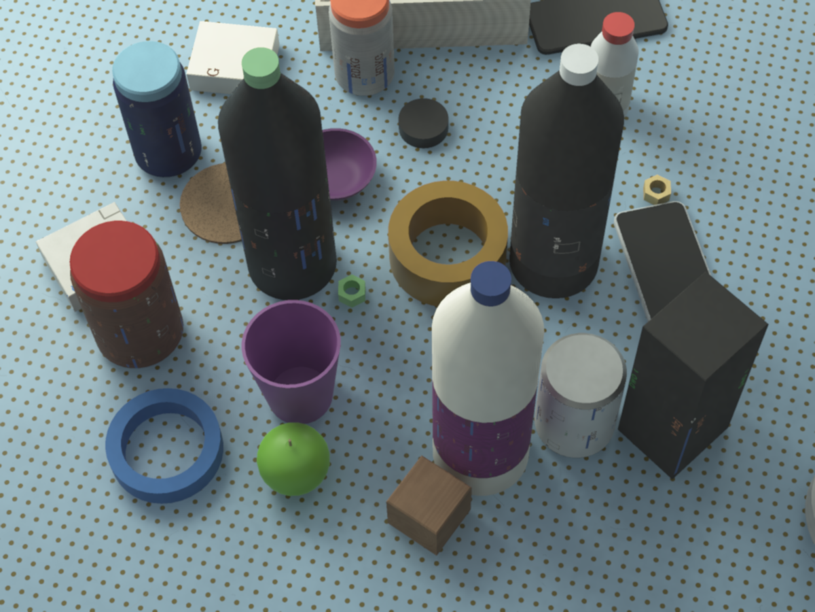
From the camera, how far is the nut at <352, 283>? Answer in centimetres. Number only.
148
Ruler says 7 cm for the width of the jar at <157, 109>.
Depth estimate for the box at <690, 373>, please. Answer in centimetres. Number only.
126
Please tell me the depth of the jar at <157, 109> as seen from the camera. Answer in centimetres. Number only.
149
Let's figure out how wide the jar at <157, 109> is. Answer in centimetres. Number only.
7
